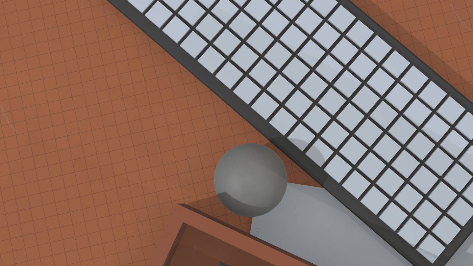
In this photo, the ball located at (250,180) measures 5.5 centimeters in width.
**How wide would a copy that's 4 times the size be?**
22 centimeters

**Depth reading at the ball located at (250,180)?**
47.4 centimeters

